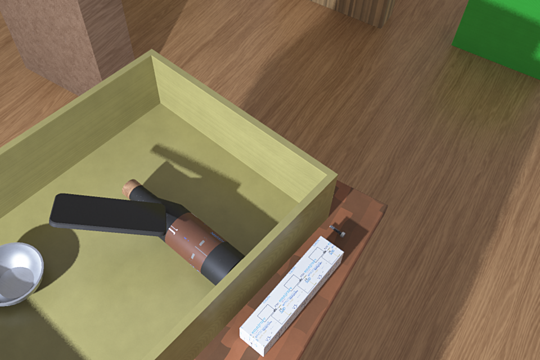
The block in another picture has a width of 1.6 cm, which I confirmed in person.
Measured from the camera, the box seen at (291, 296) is 75 cm away.
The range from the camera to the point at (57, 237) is 83.2 cm.
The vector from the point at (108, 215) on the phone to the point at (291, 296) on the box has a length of 27.9 cm.
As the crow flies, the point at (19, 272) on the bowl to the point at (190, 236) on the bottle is 26.4 cm.
